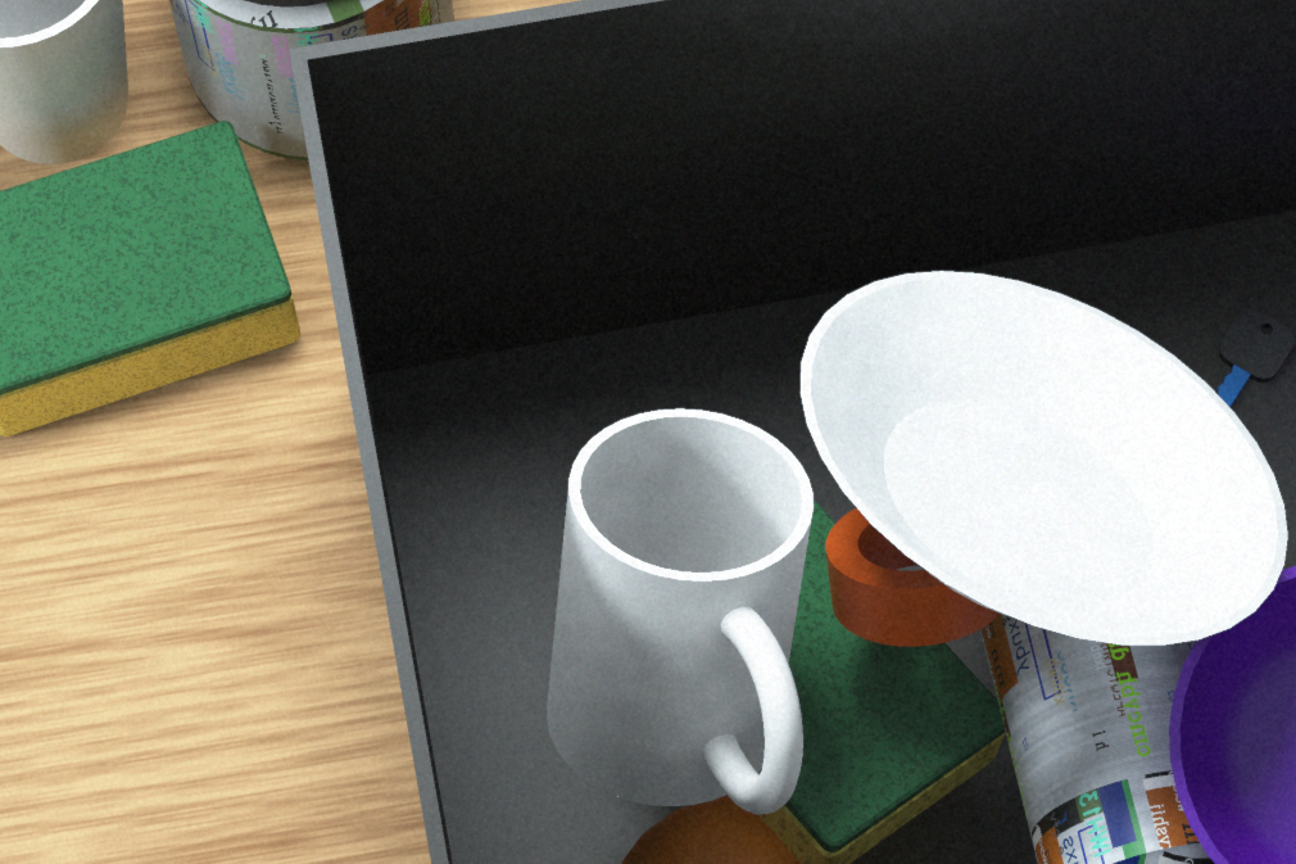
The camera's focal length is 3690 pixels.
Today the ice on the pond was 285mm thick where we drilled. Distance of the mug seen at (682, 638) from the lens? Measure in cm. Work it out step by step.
Actual size ≈ 6.3 cm
Edges: (559, 597), (795, 618)
Size in the image = sqrt((795 - 559)^2 + (618 - 597)^2) = 237 px
Distance from the camera = focal length * actual size / size in the image = 3690 * 6.3 / 237 = 98.1 cm
